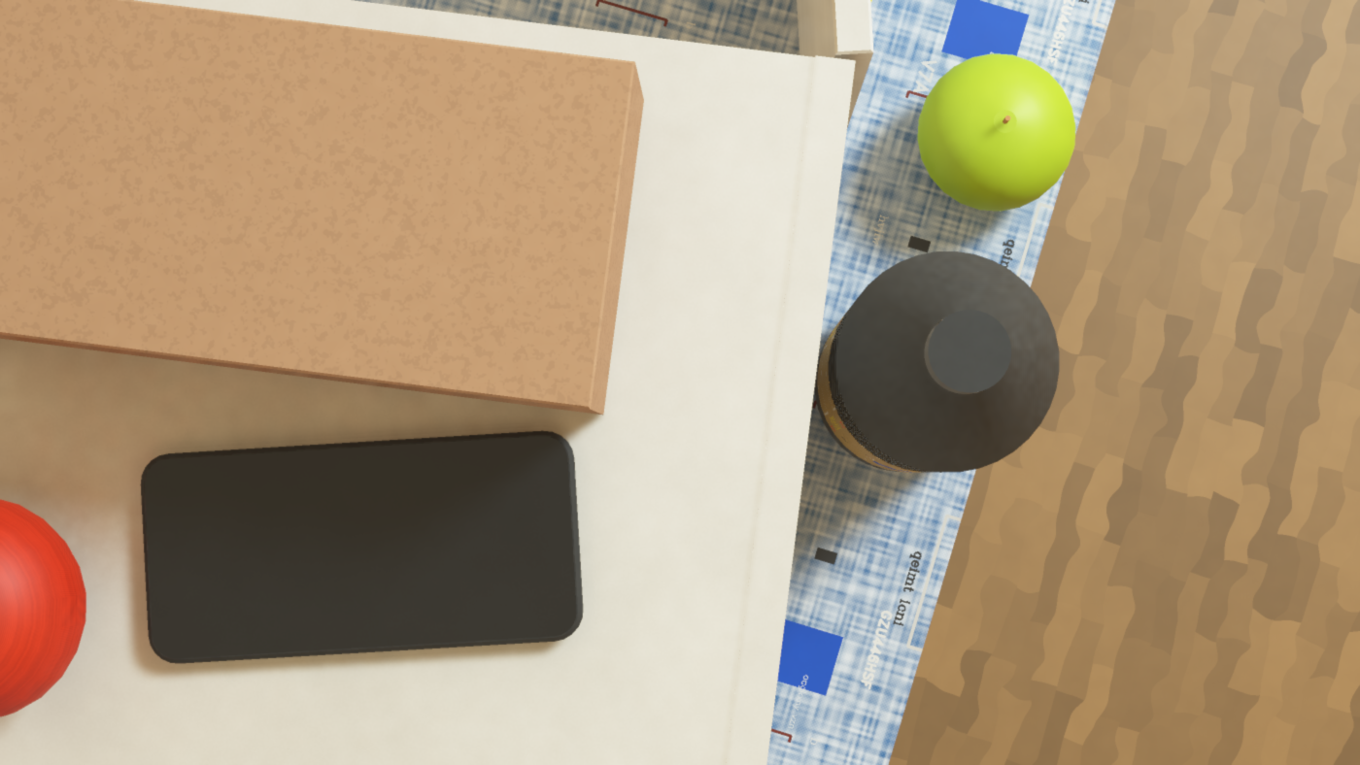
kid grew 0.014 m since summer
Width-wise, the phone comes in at 0.076 m.
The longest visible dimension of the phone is 0.156 m.
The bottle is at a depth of 0.796 m.
